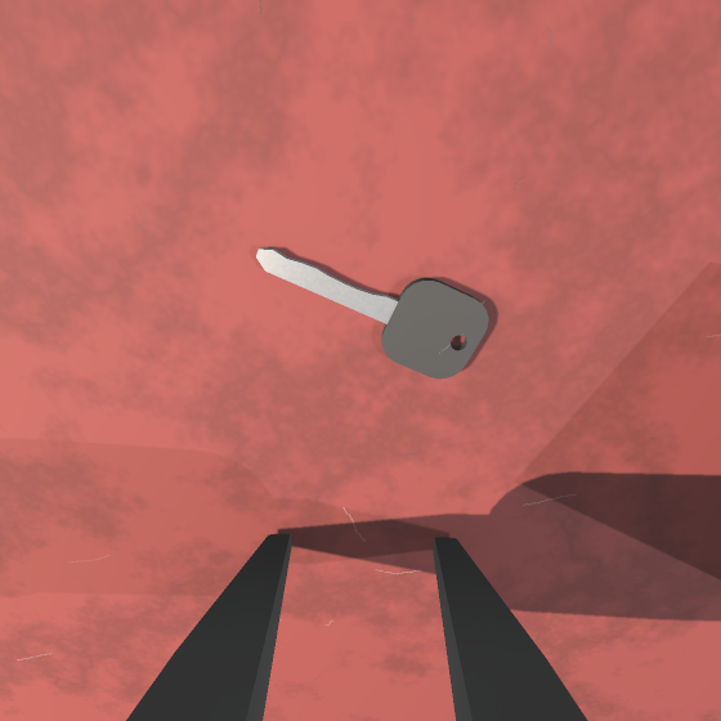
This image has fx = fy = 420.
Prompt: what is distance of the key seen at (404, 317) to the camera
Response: 99 millimetres

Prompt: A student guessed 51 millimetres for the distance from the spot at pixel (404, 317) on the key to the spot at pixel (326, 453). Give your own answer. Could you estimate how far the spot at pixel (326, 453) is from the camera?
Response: 119 millimetres

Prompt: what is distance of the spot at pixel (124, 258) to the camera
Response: 97 millimetres

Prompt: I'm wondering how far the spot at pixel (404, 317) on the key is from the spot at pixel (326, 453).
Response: 47 millimetres

